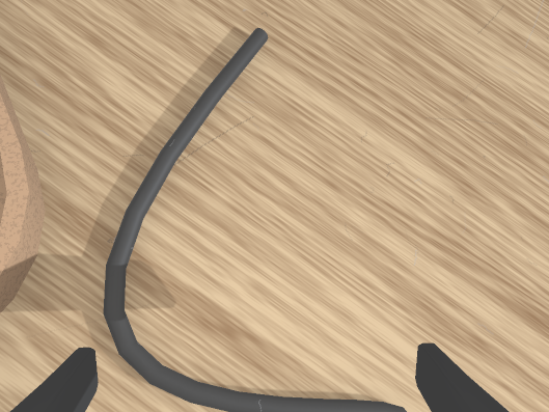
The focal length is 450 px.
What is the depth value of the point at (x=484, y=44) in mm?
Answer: ~226 mm
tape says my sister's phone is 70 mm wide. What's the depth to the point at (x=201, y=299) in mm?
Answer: ~157 mm
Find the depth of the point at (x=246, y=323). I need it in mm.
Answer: ~157 mm
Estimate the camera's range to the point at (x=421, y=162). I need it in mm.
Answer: ~195 mm
